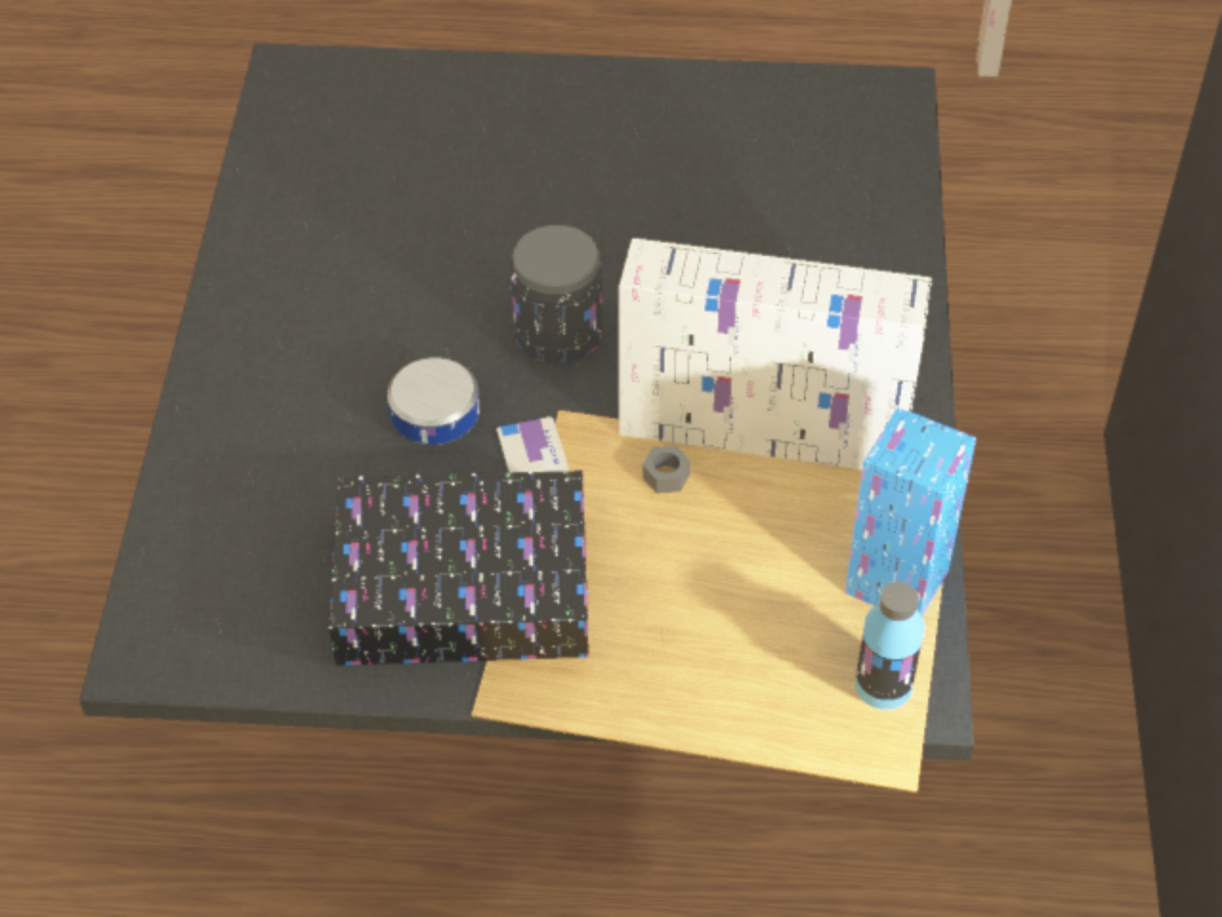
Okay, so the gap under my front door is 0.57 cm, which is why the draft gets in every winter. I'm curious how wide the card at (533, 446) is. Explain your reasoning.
Depth ≈ 191.9 cm
Opposite edges: (504, 453), (560, 442)
Apparent span = √((560 - 504)² + (453 - 442)²) = 57 px
Focal length ≈ 2050 px
Real span = depth × apparent span / focal length = 191.9 × 57 / 2050 = 5.3 cm
